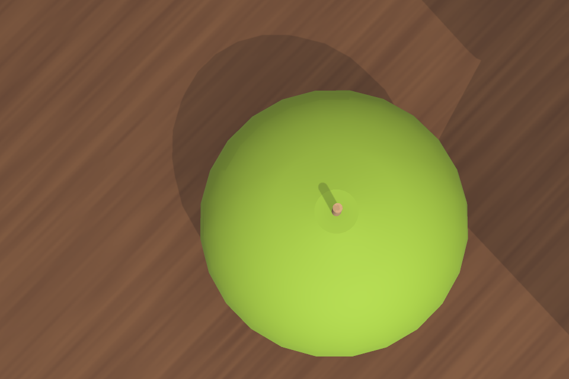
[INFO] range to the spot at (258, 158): 228 mm
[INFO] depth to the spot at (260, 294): 227 mm
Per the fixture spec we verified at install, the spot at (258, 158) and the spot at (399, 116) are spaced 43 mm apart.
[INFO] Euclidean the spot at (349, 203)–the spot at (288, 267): 24 mm
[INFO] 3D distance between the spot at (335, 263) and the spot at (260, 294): 24 mm
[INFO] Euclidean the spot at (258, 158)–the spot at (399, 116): 43 mm
